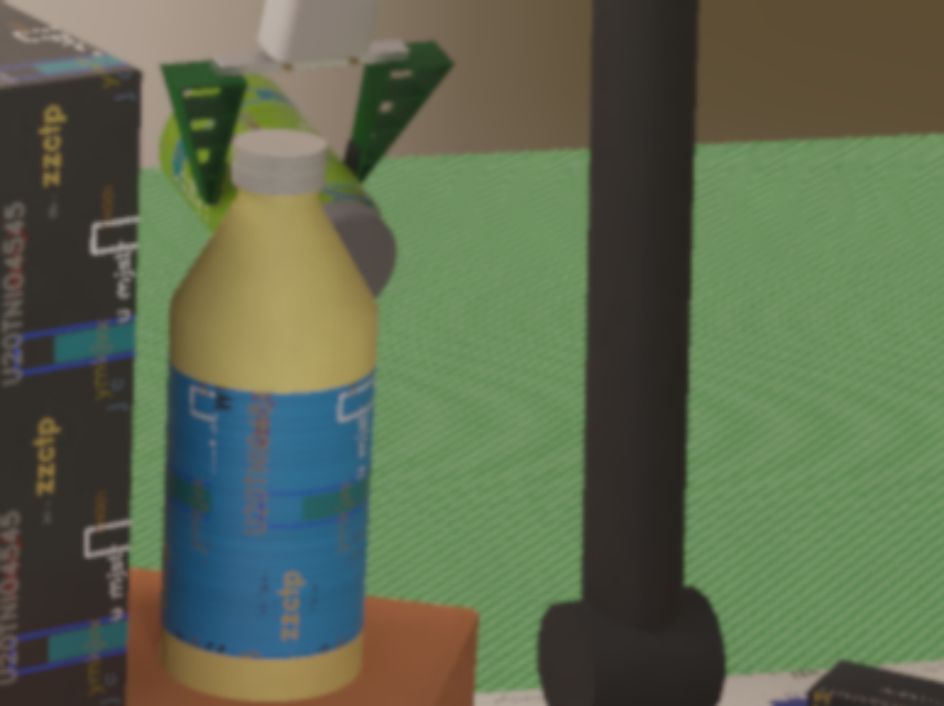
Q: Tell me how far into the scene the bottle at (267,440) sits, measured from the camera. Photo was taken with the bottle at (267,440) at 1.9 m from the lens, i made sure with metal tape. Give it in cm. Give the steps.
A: Depth = 190.0 cm (given)
Answer: 190.0 cm
